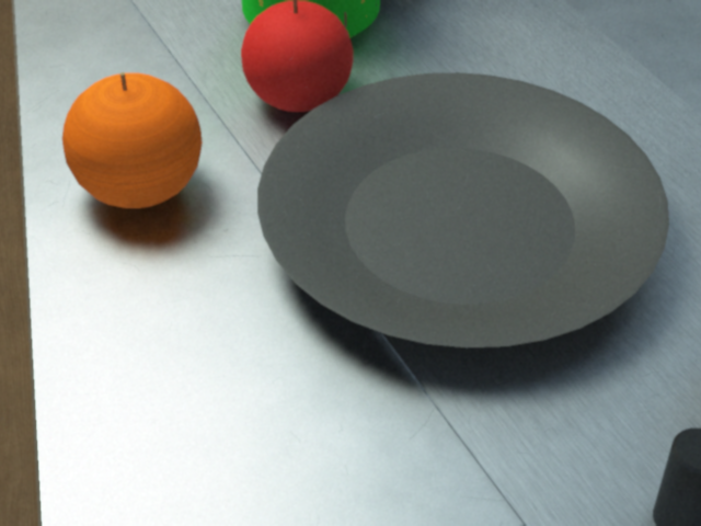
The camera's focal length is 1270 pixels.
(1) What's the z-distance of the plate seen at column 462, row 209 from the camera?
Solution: Maybe 27.2 inches.
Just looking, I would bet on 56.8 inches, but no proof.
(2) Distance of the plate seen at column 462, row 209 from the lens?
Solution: The depth is 27.2 inches.
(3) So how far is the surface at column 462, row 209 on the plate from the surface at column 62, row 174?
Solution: About 8.9 inches, straight-line.
